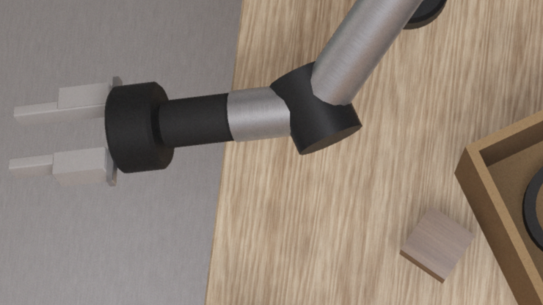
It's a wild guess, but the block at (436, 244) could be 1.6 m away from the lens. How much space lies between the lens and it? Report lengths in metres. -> 1.64 m
